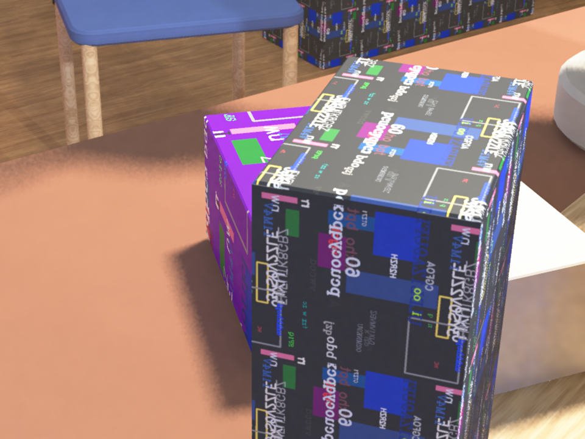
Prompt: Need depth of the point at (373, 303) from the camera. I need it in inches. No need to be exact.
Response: 13 inches

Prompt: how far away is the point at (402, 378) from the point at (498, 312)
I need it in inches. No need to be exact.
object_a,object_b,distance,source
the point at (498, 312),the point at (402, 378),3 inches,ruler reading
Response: 3 inches

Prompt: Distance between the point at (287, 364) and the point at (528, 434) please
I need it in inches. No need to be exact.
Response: 7 inches

